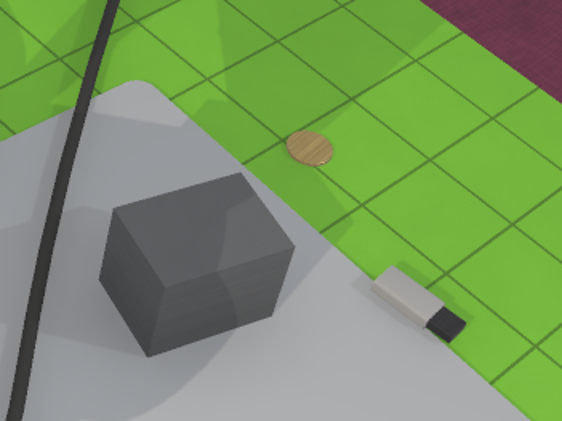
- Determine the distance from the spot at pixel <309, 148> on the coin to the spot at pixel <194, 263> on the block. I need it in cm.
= 14
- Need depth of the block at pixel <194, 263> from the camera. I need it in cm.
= 59
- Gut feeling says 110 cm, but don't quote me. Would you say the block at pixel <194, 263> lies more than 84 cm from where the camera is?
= No.
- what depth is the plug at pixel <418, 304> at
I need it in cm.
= 65
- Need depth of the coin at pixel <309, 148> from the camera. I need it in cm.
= 71
